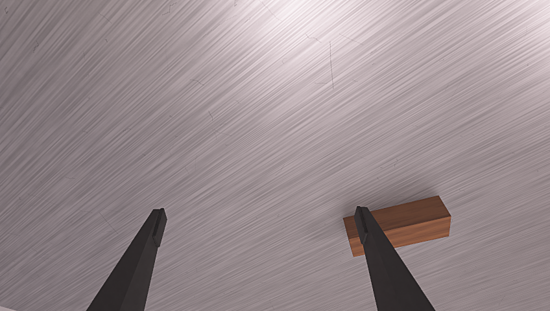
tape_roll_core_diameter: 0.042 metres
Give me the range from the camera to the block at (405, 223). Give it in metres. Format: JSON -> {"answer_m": 0.31}
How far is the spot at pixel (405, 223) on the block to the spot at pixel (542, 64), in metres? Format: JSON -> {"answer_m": 0.166}
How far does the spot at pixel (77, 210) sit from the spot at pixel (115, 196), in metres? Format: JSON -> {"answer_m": 0.042}
